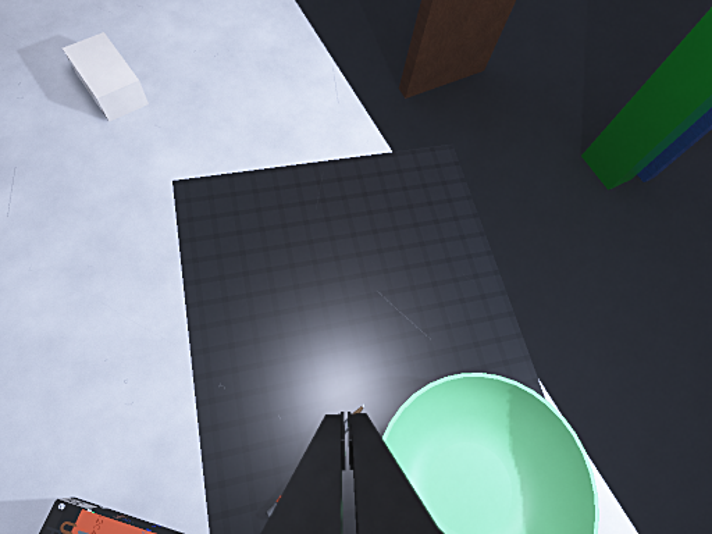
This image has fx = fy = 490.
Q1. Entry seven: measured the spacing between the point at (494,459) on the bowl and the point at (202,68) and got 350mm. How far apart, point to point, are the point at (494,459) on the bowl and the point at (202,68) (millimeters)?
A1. 350mm

